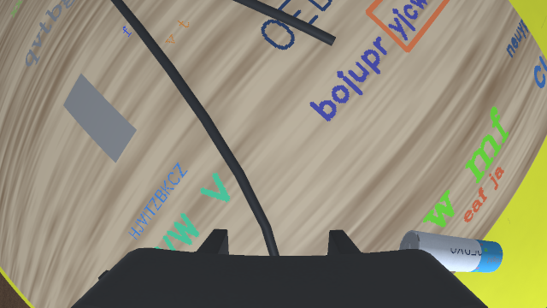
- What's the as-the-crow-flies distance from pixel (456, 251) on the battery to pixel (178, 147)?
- about 14 cm
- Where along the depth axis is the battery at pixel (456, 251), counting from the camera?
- about 10.4 cm
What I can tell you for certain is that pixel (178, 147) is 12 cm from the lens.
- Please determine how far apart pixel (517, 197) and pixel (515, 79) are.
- about 7.5 cm
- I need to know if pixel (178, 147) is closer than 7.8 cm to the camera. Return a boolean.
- false
